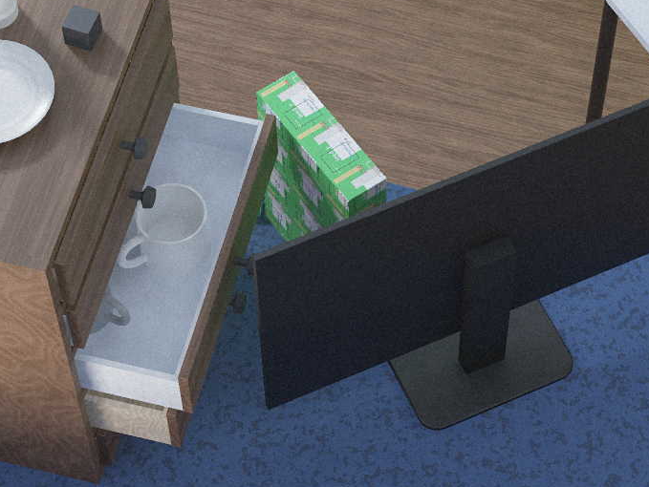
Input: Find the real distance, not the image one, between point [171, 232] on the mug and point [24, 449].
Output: ~0.33 m
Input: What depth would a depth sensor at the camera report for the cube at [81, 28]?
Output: ~2.33 m
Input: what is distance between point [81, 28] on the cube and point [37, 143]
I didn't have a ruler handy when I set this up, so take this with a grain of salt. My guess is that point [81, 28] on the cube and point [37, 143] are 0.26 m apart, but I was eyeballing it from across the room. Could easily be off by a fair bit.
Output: ~0.14 m
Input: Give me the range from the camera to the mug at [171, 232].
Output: ~2.58 m
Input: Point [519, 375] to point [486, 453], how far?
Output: ~0.12 m
